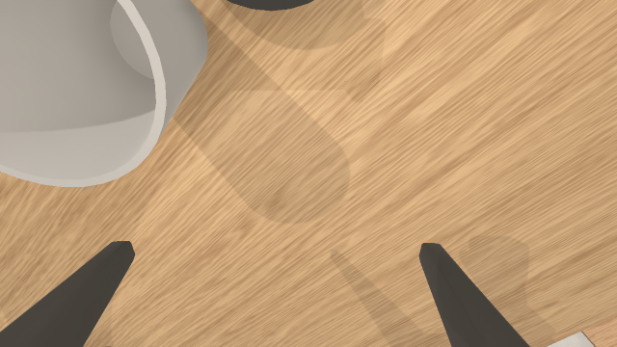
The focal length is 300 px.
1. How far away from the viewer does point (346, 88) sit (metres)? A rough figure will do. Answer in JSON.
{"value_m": 0.19}
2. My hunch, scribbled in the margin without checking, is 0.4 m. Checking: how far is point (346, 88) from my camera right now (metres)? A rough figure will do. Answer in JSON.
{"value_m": 0.19}
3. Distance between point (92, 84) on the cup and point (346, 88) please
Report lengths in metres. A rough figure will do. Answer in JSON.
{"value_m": 0.14}
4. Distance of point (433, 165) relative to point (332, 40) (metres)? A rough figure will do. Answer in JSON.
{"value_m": 0.12}
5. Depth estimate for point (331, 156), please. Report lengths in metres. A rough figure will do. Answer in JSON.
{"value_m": 0.22}
